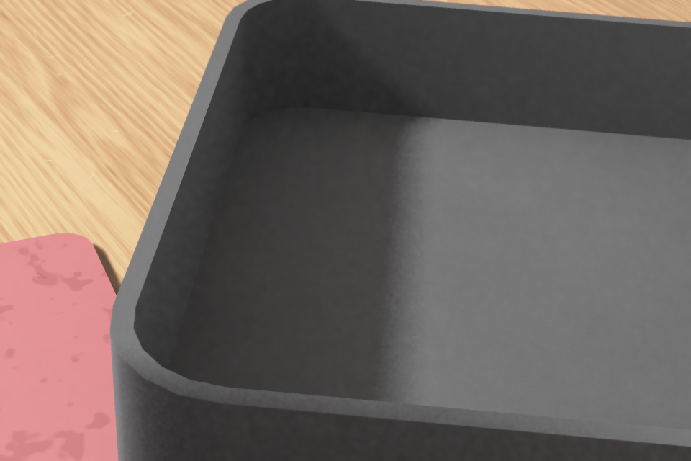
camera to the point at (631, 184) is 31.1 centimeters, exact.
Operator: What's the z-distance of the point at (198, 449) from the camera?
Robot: 19 centimeters
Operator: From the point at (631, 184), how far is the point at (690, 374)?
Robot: 7.6 centimeters
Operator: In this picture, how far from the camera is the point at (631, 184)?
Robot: 31.1 centimeters
